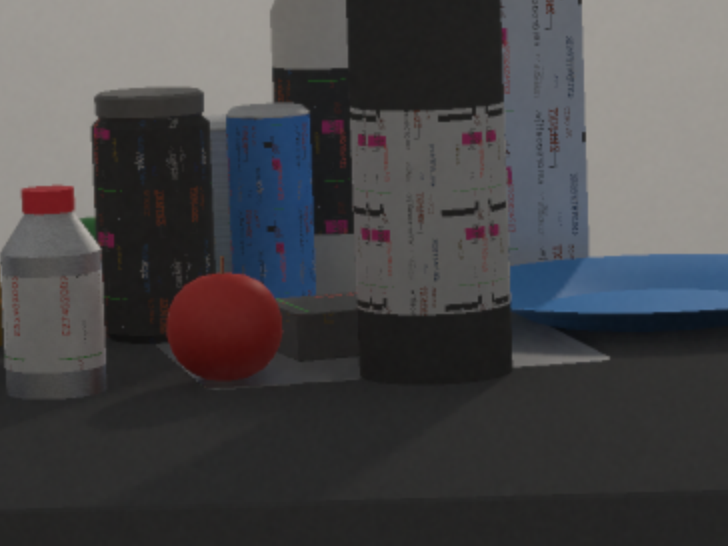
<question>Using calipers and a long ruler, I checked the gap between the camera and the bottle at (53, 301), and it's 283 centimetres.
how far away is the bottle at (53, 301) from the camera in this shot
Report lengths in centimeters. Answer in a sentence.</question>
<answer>It's 283 centimetres, as stated.</answer>
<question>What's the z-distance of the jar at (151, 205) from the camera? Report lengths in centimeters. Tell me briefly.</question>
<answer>306 centimetres from the camera.</answer>
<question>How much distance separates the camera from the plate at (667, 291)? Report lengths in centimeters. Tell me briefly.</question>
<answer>324 centimetres.</answer>
